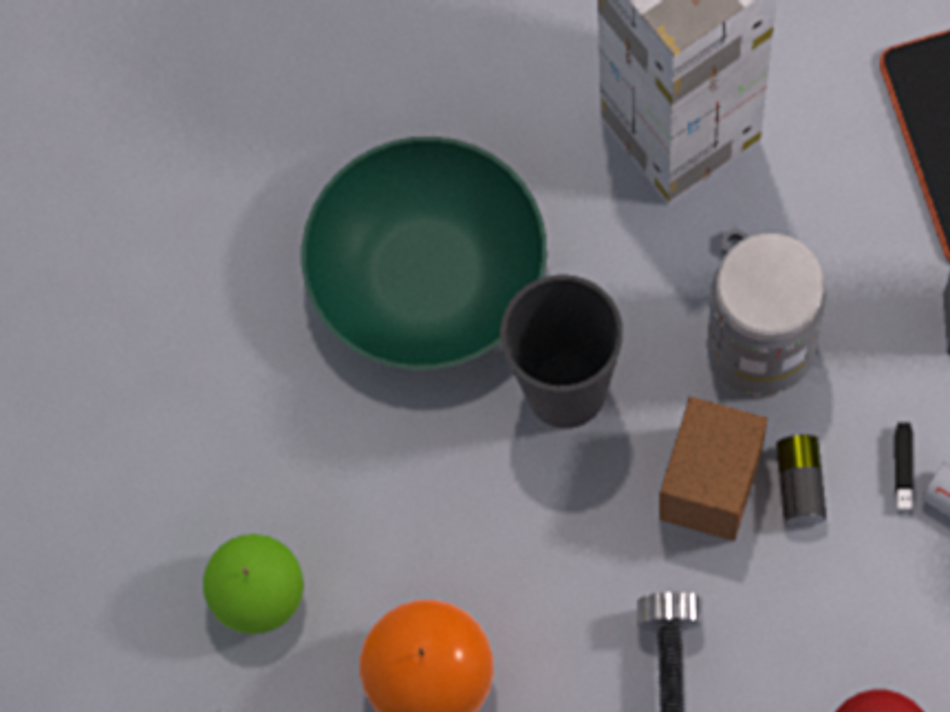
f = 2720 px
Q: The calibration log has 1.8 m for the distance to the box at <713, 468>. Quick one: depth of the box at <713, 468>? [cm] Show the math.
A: Depth ≈ 180.0 cm (from the question)
So the depth is 180.0 cm.
